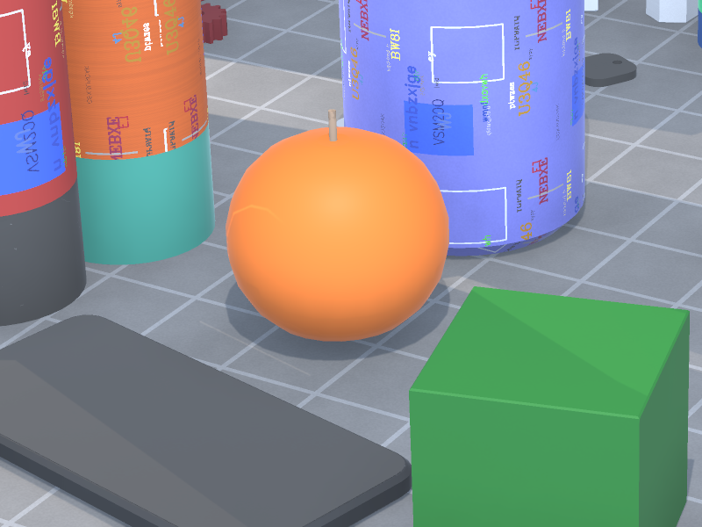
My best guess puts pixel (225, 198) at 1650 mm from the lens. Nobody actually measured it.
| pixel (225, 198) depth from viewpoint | 1016 mm |
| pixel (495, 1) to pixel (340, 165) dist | 84 mm |
